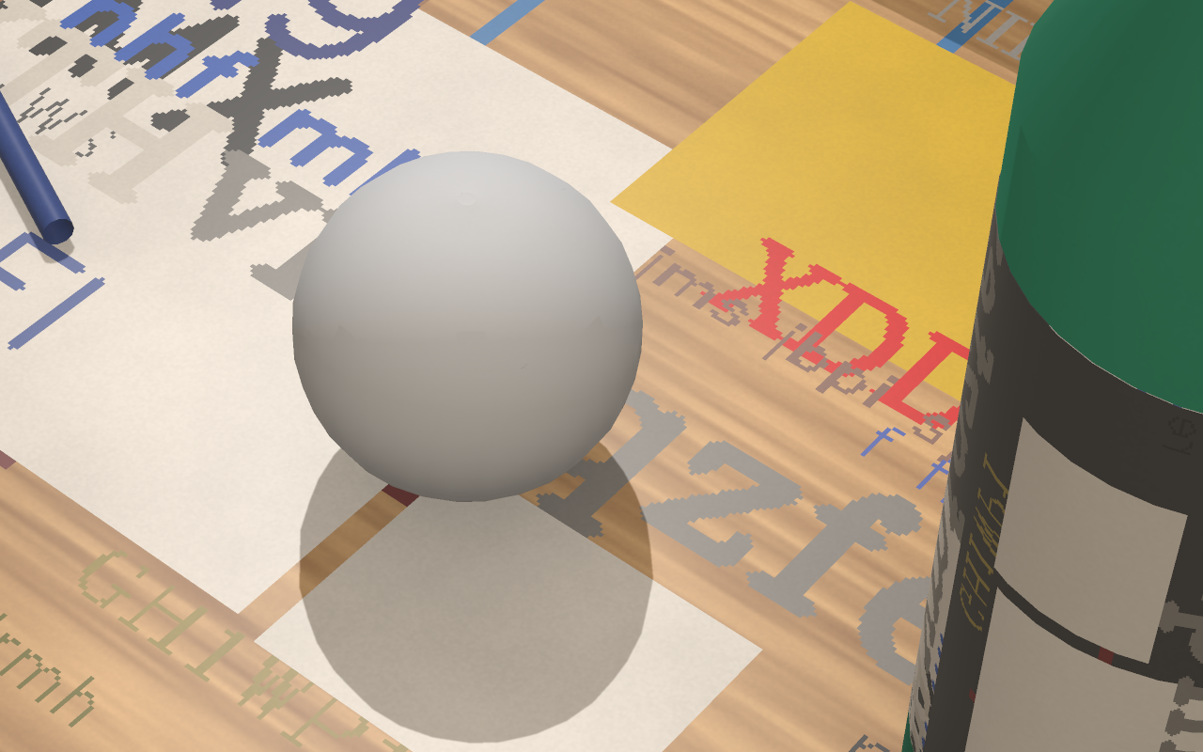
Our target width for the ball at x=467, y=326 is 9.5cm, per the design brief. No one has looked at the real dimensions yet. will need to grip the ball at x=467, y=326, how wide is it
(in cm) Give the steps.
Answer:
Depth ≈ 43.0 cm
Edges: (292, 326), (642, 326)
Size in pixels = 642 − 292 = 350 px
Focal length ≈ 2940 px
Actual size = depth × size in pixels ÷ focal length = 43.0 × 350 ÷ 2940 = 5.1 cm
